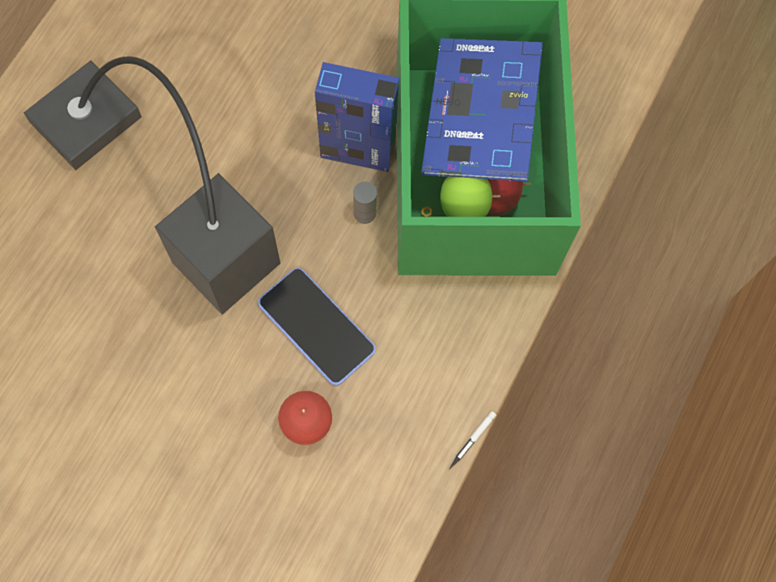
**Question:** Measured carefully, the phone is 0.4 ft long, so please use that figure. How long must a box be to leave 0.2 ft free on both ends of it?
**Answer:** 0.8 ft

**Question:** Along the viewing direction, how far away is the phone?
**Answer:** 3.7 ft

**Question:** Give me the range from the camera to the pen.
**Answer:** 3.5 ft

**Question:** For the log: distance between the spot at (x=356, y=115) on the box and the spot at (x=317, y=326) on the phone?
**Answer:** 0.7 ft

